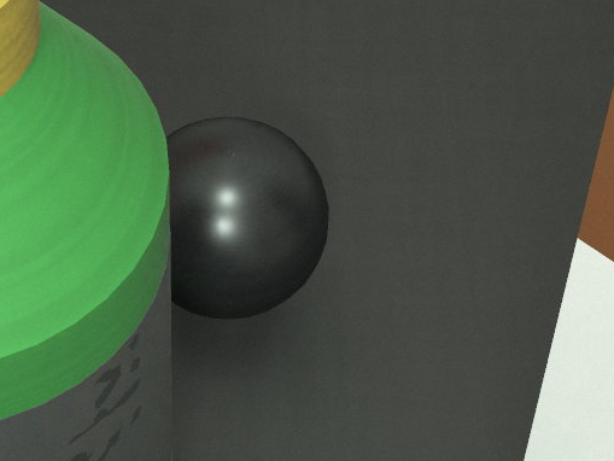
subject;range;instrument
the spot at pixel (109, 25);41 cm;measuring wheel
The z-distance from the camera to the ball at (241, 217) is 34.4 cm.
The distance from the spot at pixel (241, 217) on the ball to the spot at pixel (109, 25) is 8.1 cm.
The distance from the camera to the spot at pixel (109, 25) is 41 cm.
